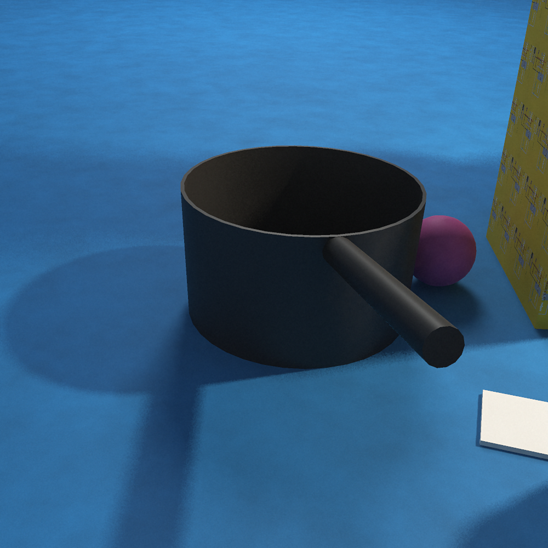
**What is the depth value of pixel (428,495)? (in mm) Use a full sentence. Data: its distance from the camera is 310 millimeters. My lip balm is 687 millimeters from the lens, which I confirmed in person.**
Along the camera's viewing axis, pixel (428,495) is 310 millimeters out.

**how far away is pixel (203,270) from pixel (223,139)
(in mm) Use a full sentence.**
Measured in 3D, the distance from pixel (223,139) to pixel (203,270) is 390 millimeters.

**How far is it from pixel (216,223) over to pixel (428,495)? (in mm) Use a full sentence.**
Pixel (216,223) and pixel (428,495) are 170 millimeters apart.

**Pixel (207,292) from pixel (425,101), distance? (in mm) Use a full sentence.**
The distance from pixel (207,292) to pixel (425,101) is 625 millimeters.

